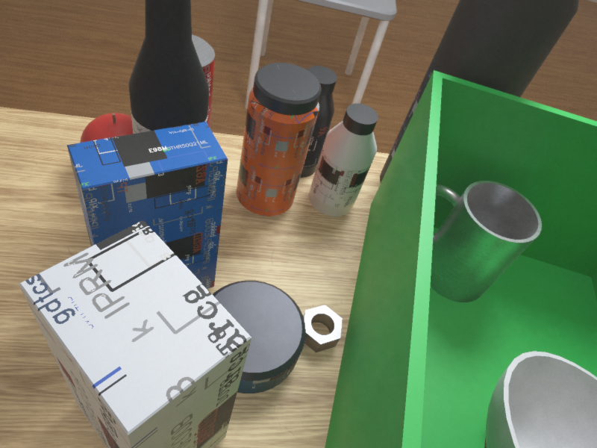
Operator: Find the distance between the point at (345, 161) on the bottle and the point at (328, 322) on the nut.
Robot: around 14.8 centimetres
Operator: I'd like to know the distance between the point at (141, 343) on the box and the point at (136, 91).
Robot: around 20.9 centimetres
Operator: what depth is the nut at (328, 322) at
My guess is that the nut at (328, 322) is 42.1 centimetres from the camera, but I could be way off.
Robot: around 40.6 centimetres
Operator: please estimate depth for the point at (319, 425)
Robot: around 35.7 centimetres
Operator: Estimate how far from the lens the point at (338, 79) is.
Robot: around 197.8 centimetres
